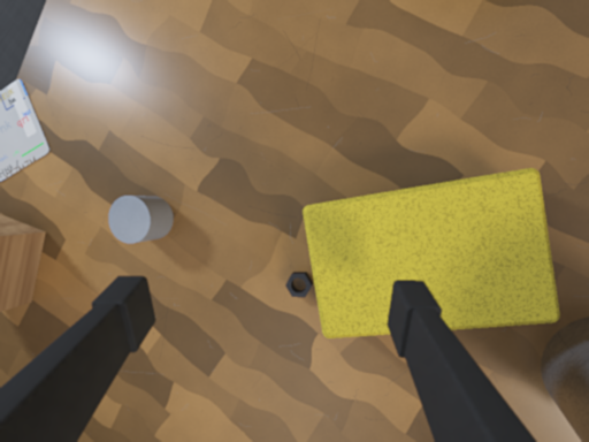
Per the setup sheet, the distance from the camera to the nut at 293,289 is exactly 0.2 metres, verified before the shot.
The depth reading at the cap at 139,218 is 0.198 metres.
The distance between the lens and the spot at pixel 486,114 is 0.176 metres.
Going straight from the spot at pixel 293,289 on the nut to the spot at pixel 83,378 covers 0.125 metres.
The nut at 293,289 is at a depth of 0.2 metres.
